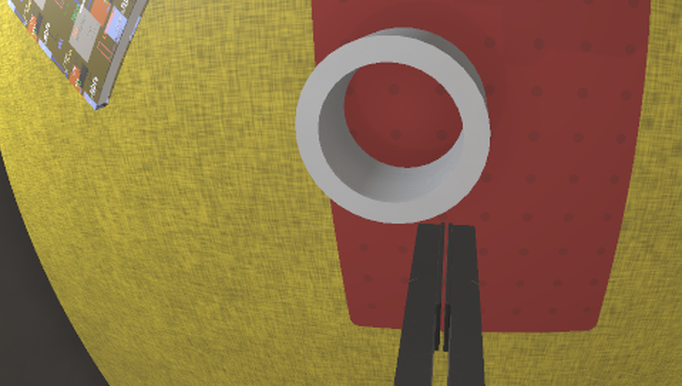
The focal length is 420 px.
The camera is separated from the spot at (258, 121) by 11.2 inches.
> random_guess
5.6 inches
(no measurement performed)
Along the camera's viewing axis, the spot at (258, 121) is 11.2 inches out.
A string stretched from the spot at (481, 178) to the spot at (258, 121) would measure 6.1 inches.
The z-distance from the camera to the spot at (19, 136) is 15.3 inches.
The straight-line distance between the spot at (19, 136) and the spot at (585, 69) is 21.6 inches.
